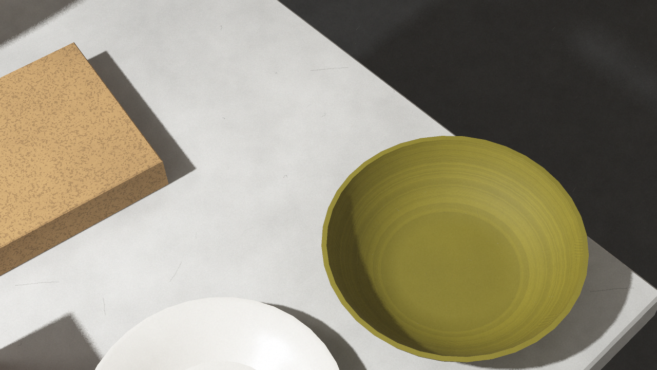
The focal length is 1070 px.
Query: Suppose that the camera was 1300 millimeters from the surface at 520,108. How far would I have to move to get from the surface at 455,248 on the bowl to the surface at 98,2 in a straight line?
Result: 245 millimeters
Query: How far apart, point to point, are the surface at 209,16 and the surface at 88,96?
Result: 90 millimeters
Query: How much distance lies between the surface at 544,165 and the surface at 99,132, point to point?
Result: 827 millimeters
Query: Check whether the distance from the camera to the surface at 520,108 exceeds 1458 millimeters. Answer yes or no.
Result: no
